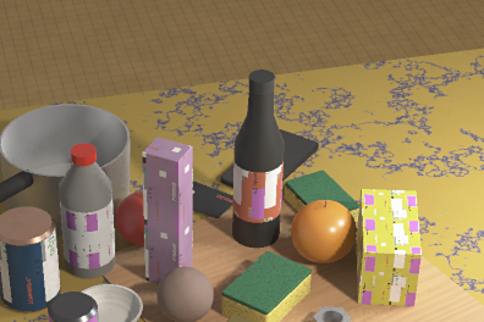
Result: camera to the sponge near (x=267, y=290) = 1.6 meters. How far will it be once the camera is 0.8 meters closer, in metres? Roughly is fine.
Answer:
0.8
